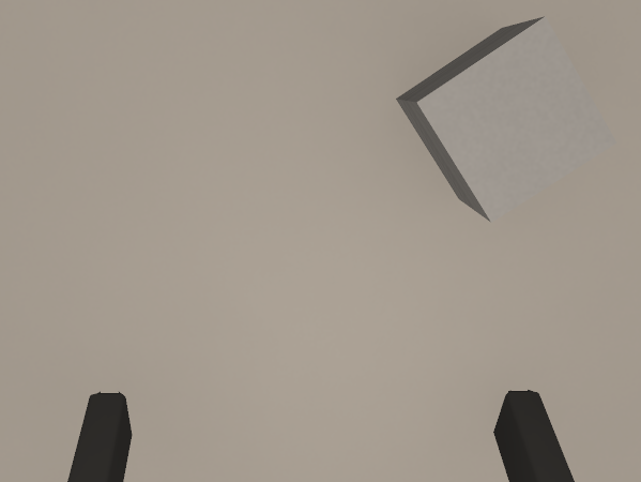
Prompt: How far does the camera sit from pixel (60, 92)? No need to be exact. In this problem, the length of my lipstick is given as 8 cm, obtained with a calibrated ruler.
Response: approx. 12 cm

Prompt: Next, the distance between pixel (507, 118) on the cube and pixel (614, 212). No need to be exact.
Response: approx. 4 cm

